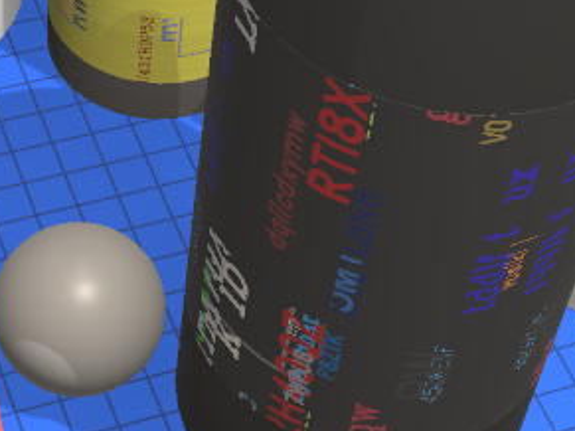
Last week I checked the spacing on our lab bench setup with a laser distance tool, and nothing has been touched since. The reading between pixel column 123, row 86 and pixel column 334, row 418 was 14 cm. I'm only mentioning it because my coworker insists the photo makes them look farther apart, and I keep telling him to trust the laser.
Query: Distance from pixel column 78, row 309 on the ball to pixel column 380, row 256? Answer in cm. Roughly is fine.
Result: 10
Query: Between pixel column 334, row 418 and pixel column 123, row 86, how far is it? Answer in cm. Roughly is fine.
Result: 14
